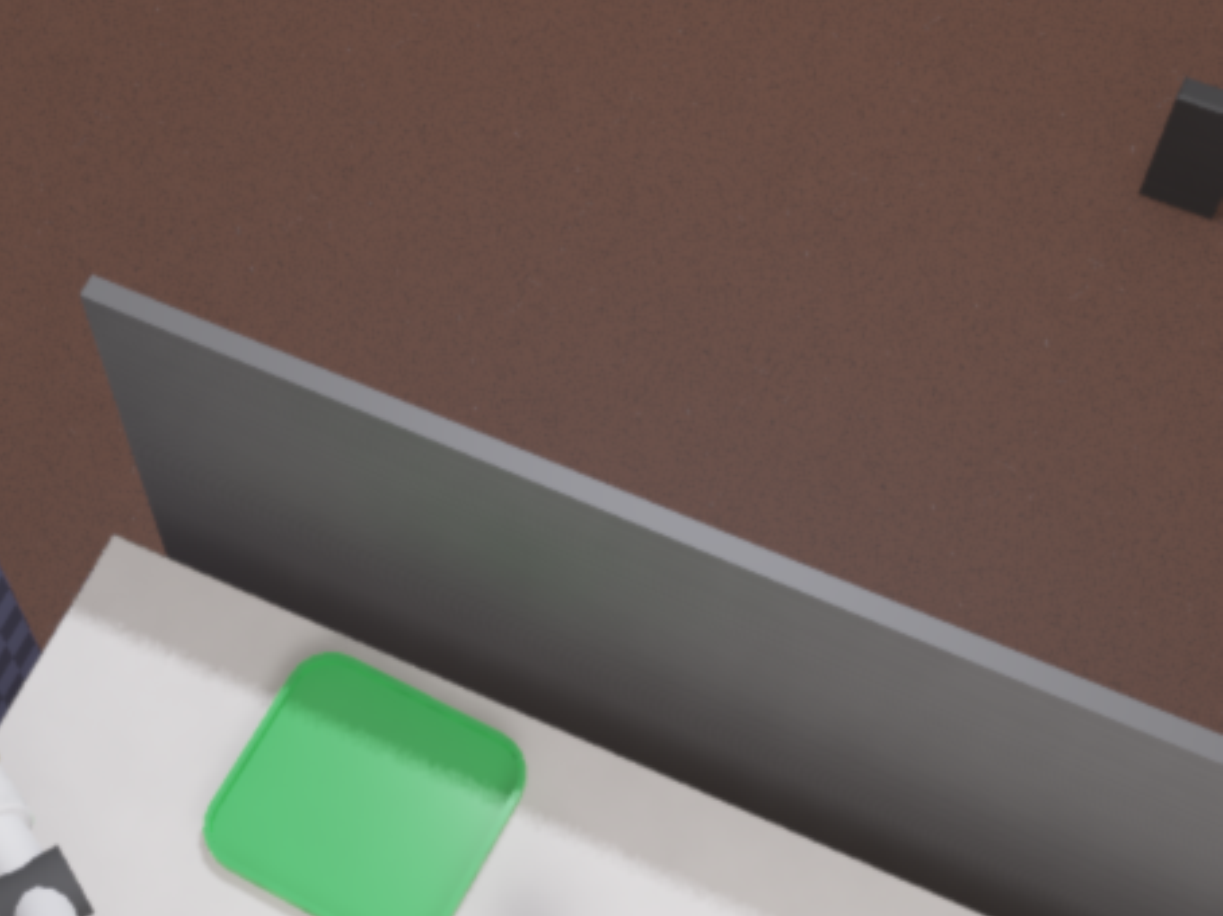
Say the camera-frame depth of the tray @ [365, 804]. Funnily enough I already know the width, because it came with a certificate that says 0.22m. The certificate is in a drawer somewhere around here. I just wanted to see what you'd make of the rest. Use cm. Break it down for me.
Real size ≈ 22.0 cm (your figure)
Edges: (248, 738), (480, 864)
Size in pixels = √((480 - 248)² + (864 - 738)²) = 264 px
Focal length ≈ 2390 px
Depth = focal length · real size / size in pixels = 2390 · 22.0 / 264 = 199.2 cm
